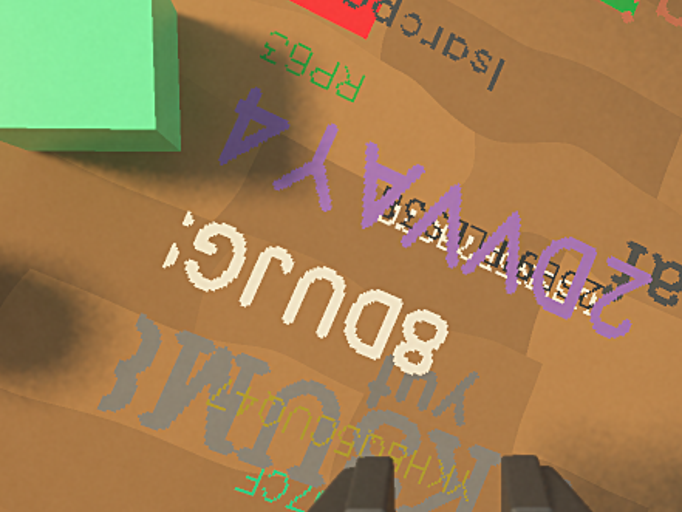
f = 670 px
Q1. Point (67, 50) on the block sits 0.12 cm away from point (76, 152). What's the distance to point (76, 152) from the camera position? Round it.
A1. Depth: 17 cm.

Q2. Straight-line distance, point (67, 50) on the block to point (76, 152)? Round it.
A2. That 0.12 cm doesn't fit this picture. I'd estimate 4 cm.

